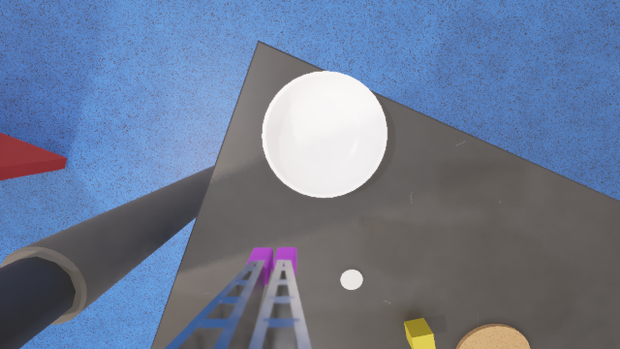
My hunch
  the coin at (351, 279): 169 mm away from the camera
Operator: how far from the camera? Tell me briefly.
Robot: 282 mm.
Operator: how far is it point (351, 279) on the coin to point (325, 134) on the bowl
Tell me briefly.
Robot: Around 161 mm.
